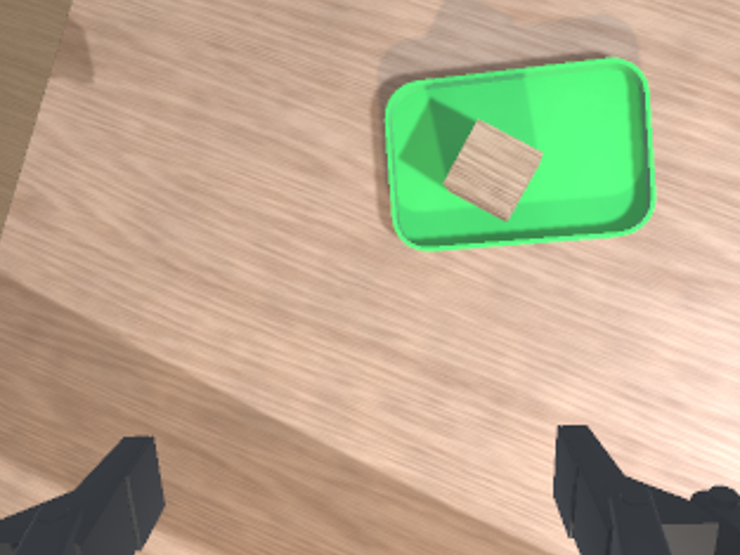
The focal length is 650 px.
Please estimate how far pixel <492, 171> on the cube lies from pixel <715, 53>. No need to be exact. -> 7 inches
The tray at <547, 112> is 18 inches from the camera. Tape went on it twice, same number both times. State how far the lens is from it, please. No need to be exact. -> 18 inches
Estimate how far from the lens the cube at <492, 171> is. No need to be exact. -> 17 inches
